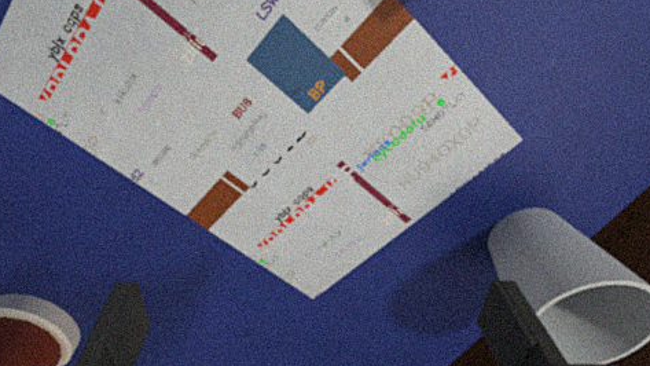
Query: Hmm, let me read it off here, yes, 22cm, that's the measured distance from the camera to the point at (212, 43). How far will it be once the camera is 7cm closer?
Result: Going by the figure you gave, it's 15cm.
